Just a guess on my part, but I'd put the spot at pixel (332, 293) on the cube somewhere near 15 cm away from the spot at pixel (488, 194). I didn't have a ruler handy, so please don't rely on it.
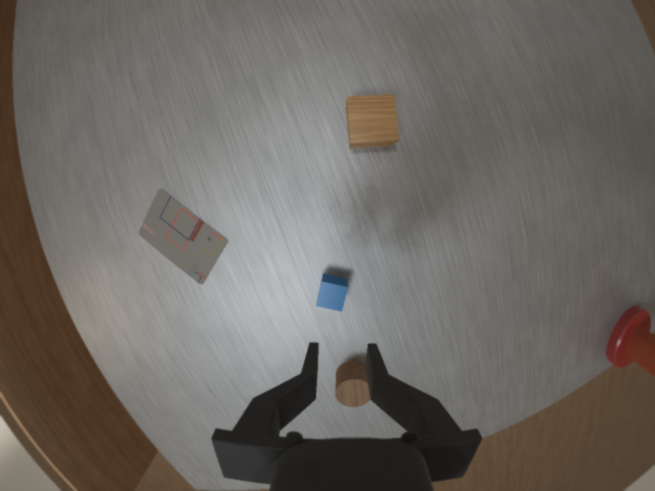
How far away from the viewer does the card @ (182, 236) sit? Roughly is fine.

26 cm

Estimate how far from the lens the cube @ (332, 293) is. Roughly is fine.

24 cm

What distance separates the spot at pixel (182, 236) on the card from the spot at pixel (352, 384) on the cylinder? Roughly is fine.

20 cm

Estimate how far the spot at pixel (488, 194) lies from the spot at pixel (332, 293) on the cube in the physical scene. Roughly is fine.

16 cm

